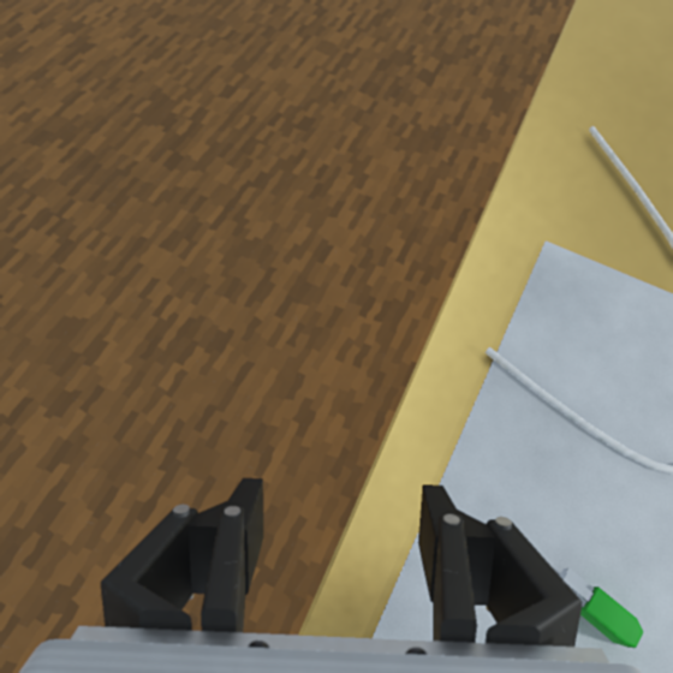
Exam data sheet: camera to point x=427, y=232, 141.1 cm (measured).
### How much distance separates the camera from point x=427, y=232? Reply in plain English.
That's 141.1 cm.

